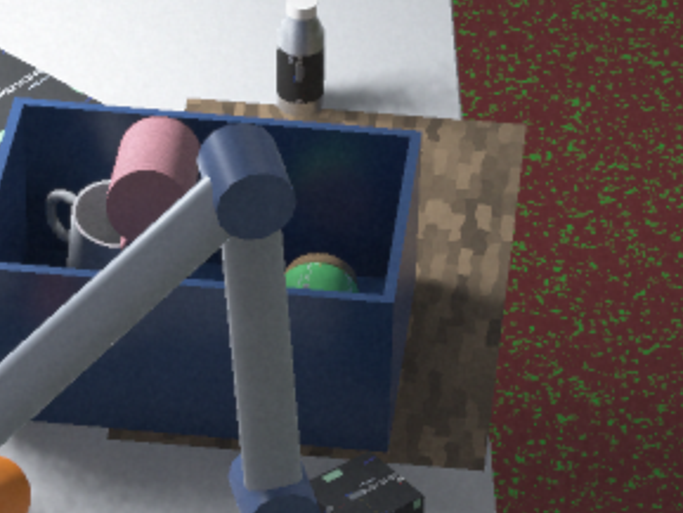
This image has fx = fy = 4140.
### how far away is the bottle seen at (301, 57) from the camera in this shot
4.08 m.

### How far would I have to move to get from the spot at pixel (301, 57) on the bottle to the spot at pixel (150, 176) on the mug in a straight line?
0.45 m.

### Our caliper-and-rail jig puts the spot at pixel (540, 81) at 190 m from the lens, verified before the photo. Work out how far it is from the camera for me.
Roughly 5.45 m. The 190 m figure must have the wrong number or unit.

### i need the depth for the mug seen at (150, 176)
3.66 m.

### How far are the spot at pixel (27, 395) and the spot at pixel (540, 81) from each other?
2.4 m.

